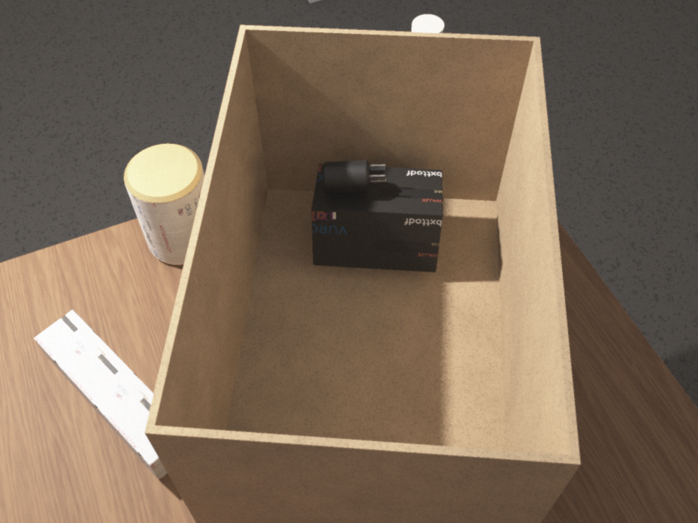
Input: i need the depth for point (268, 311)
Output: Roughly 771 mm.
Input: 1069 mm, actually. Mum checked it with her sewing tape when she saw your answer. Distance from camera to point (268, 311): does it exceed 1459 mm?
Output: No.
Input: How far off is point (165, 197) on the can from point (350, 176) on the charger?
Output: Roughly 238 mm.
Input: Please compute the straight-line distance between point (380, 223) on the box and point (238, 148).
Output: Roughly 211 mm.
